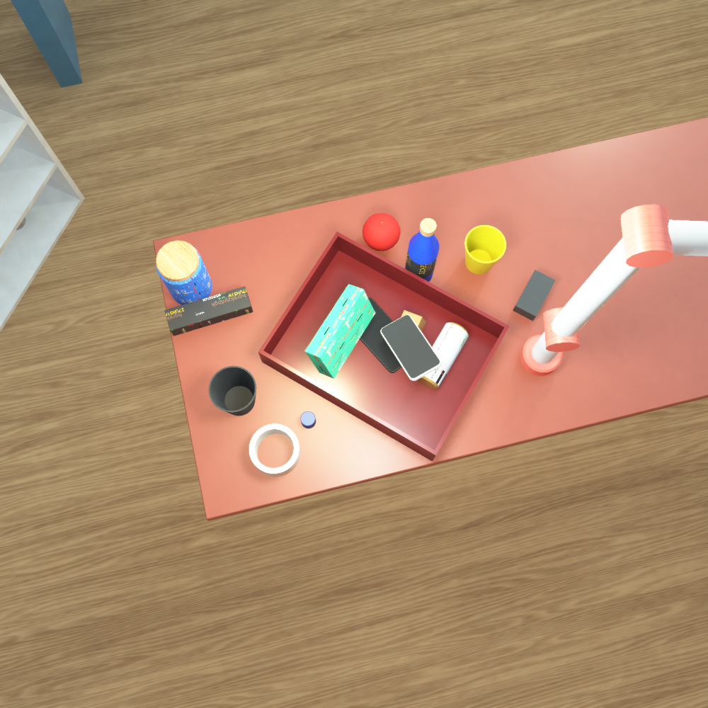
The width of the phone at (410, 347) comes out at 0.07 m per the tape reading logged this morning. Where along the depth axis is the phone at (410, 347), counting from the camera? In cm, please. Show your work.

Real size = 7.0 cm (given)
Edge pixels: (395, 357), (425, 338)
Size in the image = sqrt((425 - 395)**2 + (357 - 338)**2) = 36 px
Focal length ~ 820 px
Depth = focal length * real size / size in the image = 820 * 7.0 / 36 = 159.4 cm
